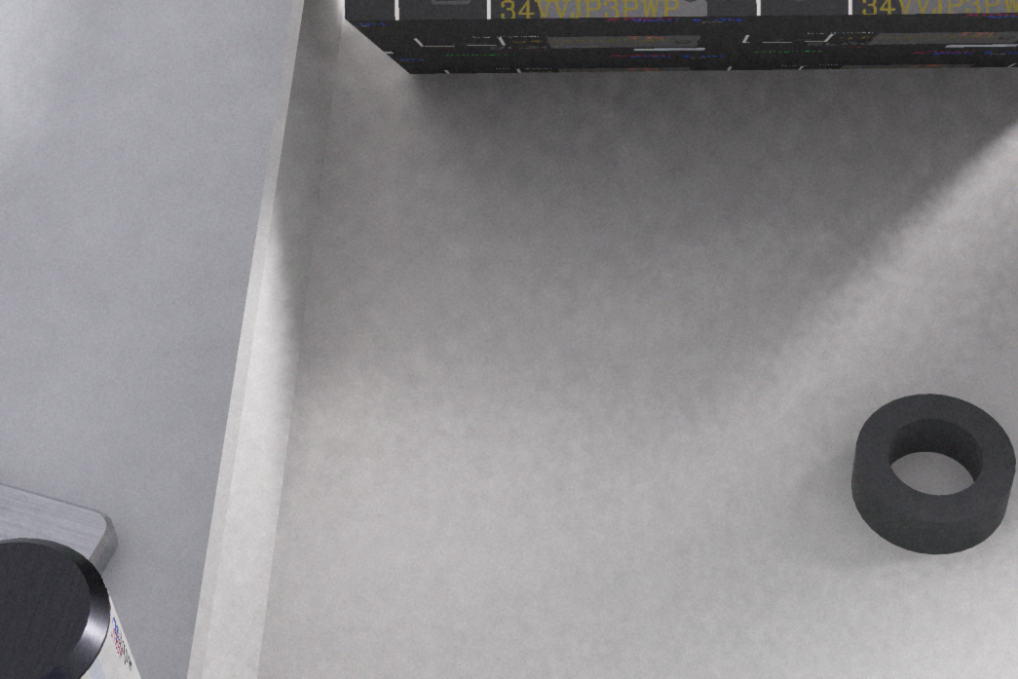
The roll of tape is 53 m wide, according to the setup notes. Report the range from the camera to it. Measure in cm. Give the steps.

53 m can't be right, so I'll go by the picture.
Actual span ≈ 5.3 cm
Edges: (854, 455), (1009, 492)
Span in the image = √((1009 - 854)² + (492 - 455)²) = 159 px
Focal length ≈ 1980 px
Distance from the camera = focal length · actual span / span in the image = 1980 · 5.3 / 159 = 66.0 cm
